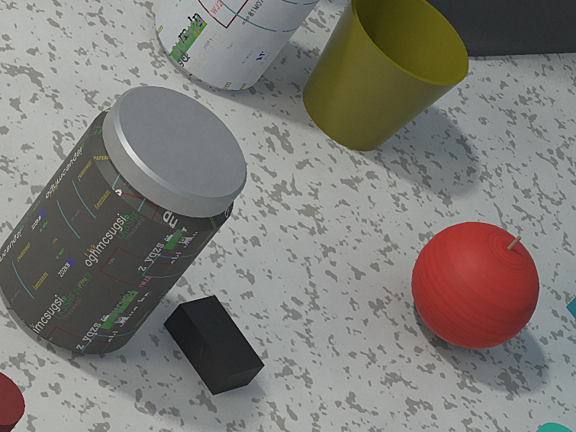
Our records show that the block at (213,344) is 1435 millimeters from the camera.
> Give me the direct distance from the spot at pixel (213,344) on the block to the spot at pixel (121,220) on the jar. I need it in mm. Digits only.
142
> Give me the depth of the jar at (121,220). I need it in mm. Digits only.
1322
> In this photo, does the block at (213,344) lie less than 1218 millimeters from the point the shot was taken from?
No.
